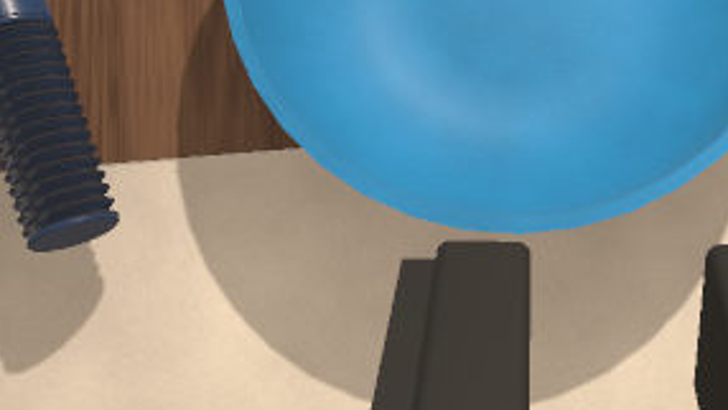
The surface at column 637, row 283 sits 24.4 cm from the camera.
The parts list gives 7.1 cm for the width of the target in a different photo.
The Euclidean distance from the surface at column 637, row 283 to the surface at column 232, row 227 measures 9.4 cm.
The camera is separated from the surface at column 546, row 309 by 24.8 cm.
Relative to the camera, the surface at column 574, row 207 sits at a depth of 22.2 cm.
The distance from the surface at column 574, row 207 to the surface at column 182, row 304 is 9.6 cm.
